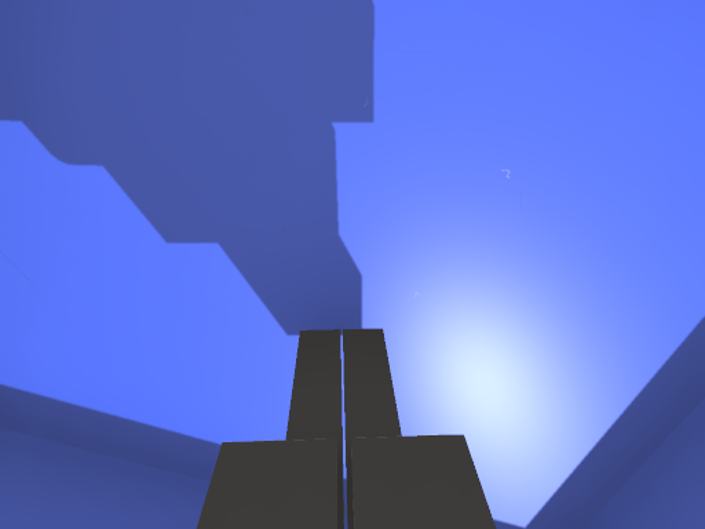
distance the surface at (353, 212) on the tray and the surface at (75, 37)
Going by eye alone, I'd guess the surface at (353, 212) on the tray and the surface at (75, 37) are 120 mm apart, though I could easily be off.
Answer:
~78 mm
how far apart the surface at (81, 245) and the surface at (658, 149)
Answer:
~160 mm
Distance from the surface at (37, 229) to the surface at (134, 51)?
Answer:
~57 mm
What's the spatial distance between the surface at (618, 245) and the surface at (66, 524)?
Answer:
~185 mm
